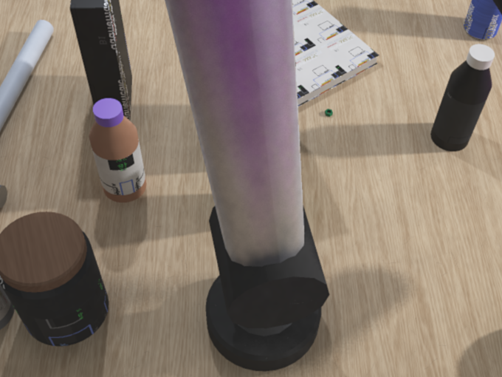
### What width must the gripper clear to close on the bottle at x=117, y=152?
Around 5 centimeters, I'd say.

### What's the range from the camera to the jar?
Approximately 60 centimeters.

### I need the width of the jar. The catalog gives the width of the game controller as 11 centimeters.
I'd estimate 8 centimeters.

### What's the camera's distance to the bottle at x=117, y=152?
About 74 centimeters from the camera.

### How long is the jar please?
Probably 14 centimeters.

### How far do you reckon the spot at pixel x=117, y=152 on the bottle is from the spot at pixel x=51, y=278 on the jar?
About 19 centimeters apart.

